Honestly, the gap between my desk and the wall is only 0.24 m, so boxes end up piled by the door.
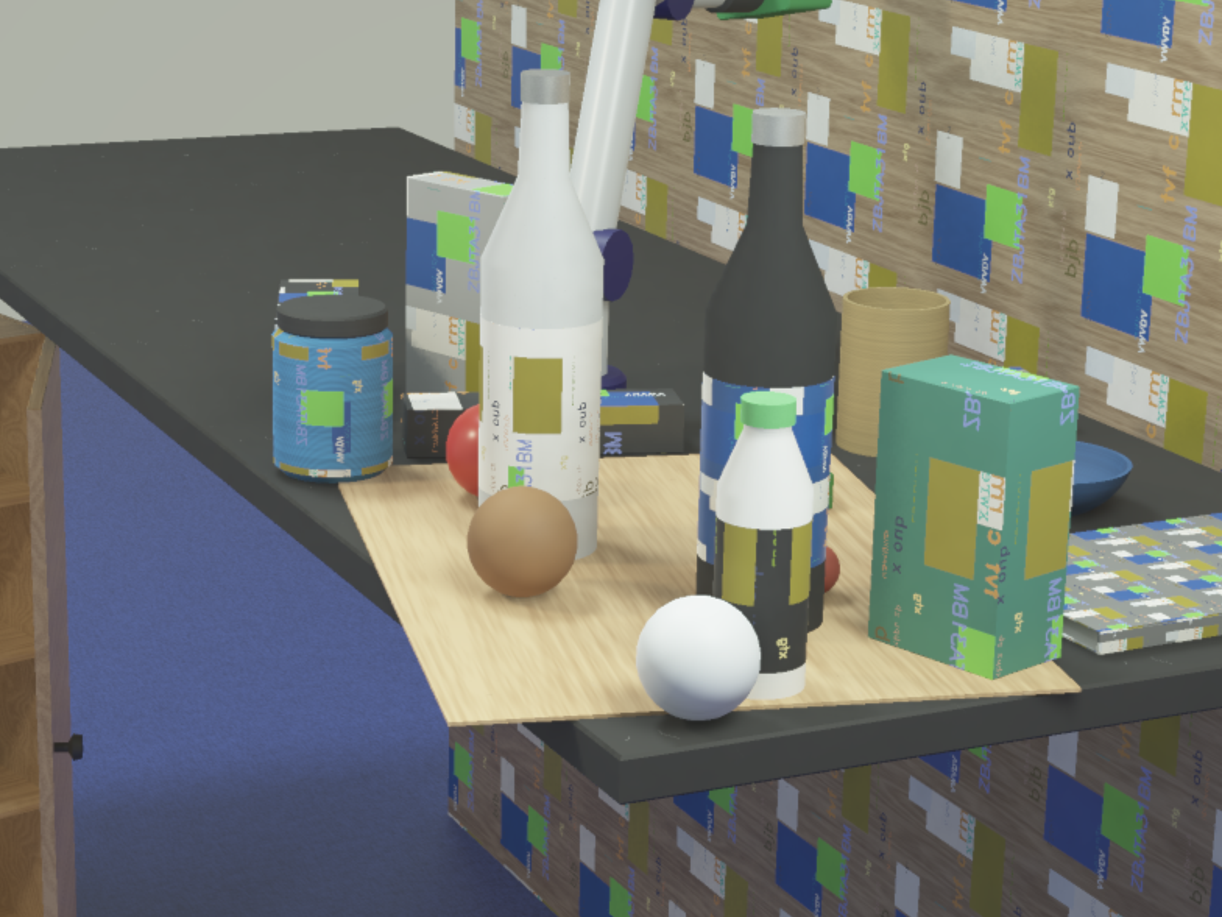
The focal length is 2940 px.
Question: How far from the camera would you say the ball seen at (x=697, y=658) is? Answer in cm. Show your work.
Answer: Physical size ≈ 6.5 cm
Endpoints: (636, 658), (759, 658)
Size in pixels = 759 − 636 = 123 px
Depth = focal length × physical size ÷ size in pixels = 2940 × 6.5 ÷ 123 = 155.4 cm
